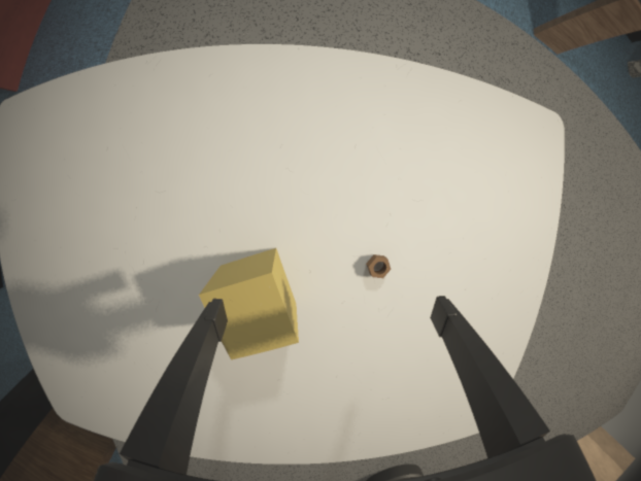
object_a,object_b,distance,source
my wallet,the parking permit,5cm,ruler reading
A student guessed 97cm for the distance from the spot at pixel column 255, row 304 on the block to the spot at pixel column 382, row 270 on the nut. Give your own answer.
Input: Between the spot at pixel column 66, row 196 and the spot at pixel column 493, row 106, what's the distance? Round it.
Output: 39cm
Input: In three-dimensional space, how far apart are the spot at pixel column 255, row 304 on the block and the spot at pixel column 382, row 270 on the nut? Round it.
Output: 11cm
